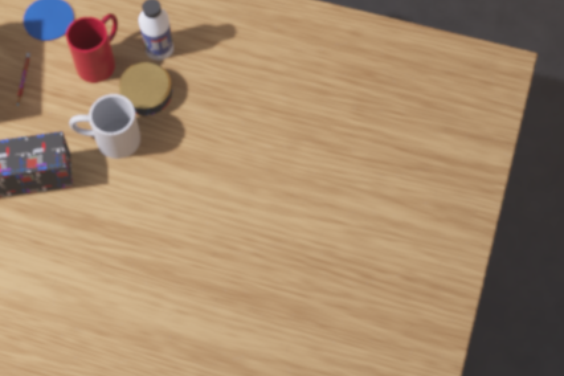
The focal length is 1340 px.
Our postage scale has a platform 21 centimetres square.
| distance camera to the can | 216 centimetres. |
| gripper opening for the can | 8 centimetres. |
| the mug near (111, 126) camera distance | 216 centimetres. |
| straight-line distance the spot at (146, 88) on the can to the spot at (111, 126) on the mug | 8 centimetres. |
